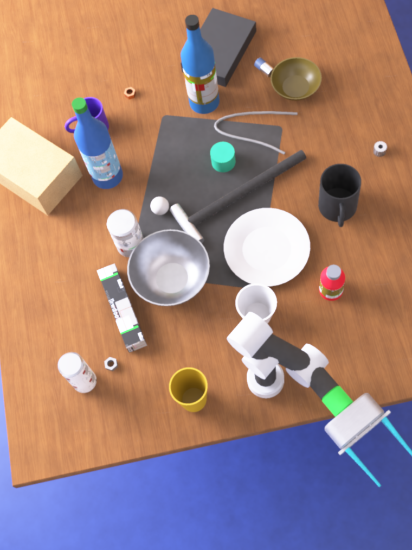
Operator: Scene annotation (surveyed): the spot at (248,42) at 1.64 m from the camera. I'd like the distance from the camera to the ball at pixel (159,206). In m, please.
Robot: 1.49 m
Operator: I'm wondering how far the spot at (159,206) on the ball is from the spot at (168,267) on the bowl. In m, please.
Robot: 0.12 m
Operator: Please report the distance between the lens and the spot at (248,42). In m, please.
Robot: 1.64 m
